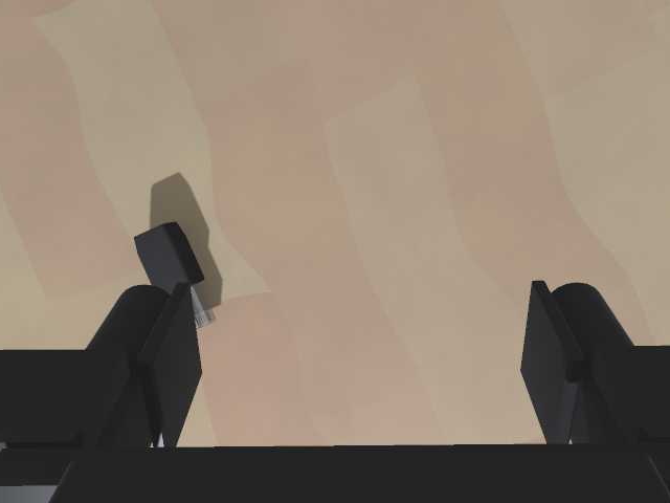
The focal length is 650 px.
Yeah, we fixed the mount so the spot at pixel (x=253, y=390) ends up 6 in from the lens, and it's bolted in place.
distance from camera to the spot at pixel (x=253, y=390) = 6 in
